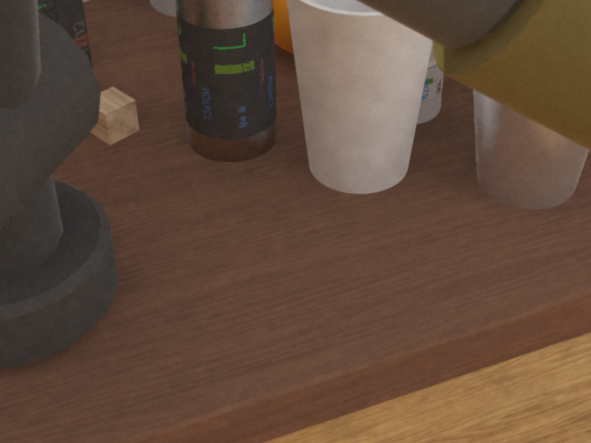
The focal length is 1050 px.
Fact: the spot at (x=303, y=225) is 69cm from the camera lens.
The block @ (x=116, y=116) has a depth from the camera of 76cm.
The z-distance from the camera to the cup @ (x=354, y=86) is 65cm.
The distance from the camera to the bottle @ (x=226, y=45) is 69cm.
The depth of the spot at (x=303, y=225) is 69cm.
